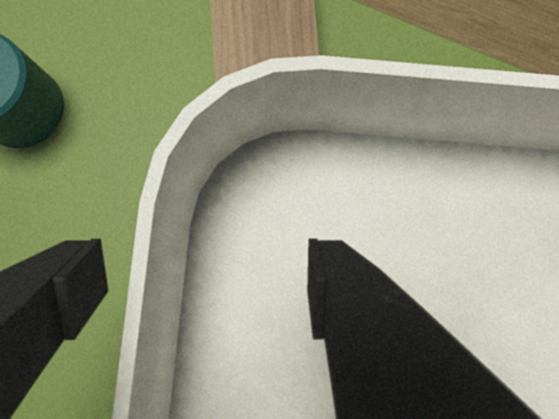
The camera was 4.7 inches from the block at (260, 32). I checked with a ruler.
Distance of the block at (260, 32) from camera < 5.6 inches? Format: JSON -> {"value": true}
